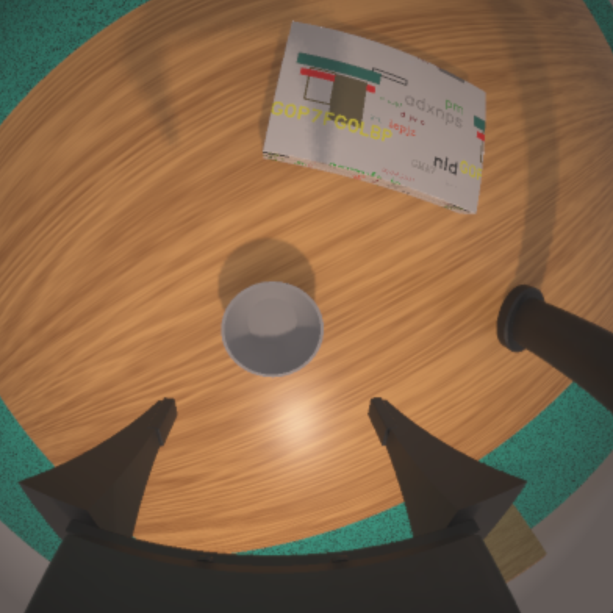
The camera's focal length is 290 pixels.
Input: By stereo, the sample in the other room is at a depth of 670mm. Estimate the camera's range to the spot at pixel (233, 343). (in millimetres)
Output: 266mm
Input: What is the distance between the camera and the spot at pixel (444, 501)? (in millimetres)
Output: 70mm
